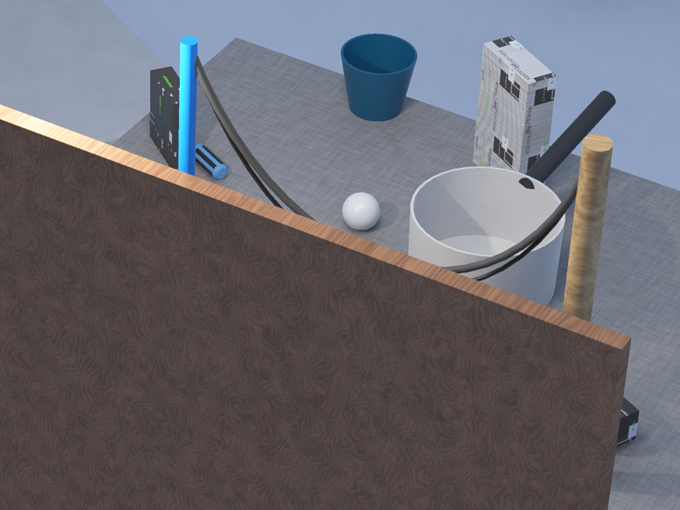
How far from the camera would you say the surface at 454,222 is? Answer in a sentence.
Relative to the camera, the surface at 454,222 sits at a depth of 3.21 metres.

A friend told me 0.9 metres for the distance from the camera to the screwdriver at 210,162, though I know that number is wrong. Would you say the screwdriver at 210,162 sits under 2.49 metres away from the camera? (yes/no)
no

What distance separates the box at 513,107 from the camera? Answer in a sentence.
The box at 513,107 sits 3.23 metres from the camera.

